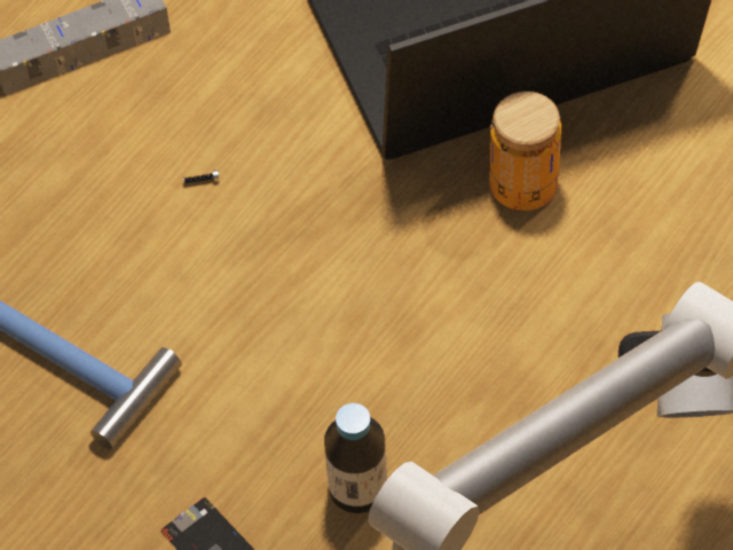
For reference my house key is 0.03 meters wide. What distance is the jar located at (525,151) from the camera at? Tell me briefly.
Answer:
2.32 meters or so.
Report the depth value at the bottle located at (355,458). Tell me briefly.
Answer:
About 2.14 meters.
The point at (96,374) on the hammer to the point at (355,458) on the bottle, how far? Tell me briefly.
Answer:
roughly 0.3 meters
